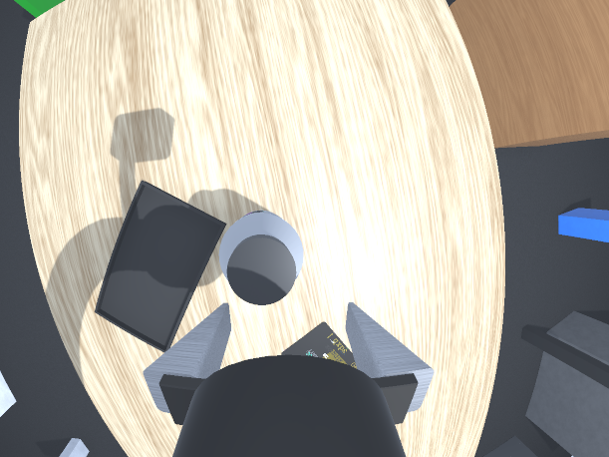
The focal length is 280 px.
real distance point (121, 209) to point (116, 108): 9.8 cm.
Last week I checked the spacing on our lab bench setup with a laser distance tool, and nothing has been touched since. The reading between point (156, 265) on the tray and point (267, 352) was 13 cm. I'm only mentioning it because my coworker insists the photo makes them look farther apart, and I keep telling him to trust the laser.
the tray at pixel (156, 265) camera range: 22.2 cm.
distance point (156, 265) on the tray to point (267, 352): 13 cm.
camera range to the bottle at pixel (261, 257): 11.6 cm.
